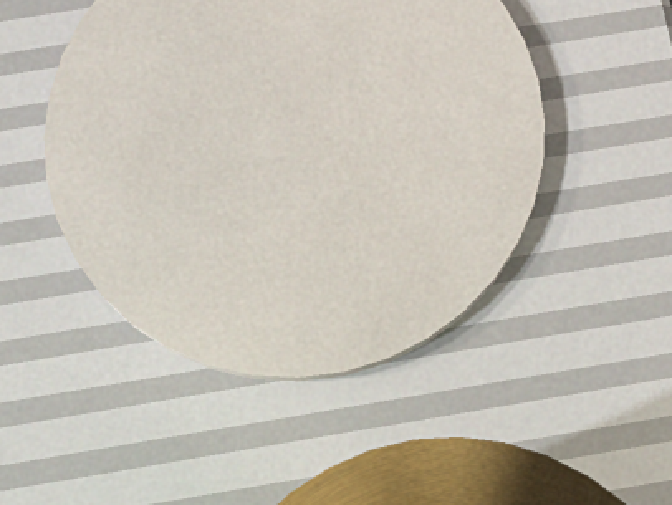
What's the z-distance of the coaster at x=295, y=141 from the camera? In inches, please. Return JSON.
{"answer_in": 11.3}

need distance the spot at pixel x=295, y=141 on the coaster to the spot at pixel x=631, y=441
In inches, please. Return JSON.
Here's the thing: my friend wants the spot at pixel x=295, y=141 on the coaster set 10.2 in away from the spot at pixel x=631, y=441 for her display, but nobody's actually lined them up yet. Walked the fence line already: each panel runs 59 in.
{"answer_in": 3}

